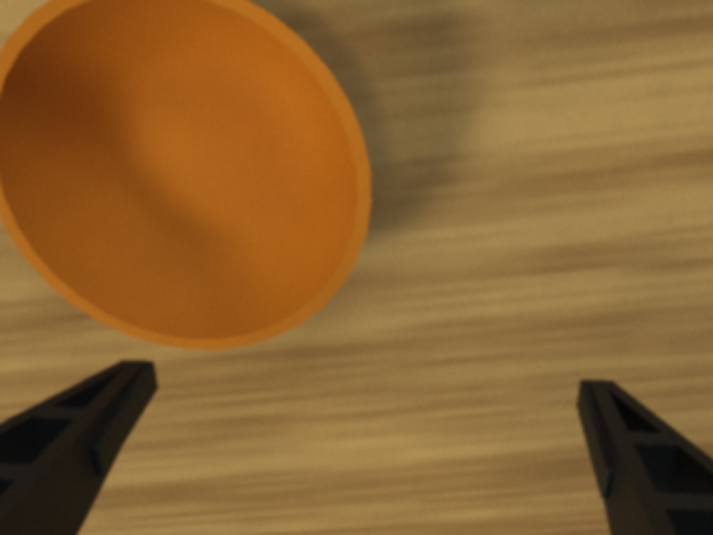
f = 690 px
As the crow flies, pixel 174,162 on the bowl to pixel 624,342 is 5in.
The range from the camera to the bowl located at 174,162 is 7in.
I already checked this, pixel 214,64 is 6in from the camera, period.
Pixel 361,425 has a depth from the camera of 8in.
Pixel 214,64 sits 6in from the camera.
